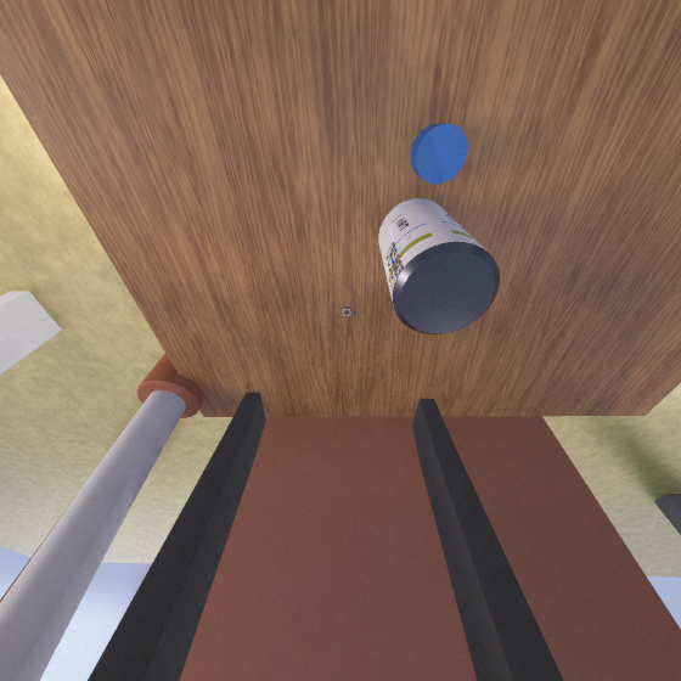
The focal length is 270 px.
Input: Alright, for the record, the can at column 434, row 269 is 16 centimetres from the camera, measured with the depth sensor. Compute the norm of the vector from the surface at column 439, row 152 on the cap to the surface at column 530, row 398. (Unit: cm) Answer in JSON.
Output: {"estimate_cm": 37.4}
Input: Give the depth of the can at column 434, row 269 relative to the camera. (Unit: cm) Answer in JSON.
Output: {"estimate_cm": 16}
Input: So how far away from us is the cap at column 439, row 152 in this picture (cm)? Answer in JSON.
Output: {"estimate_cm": 20.3}
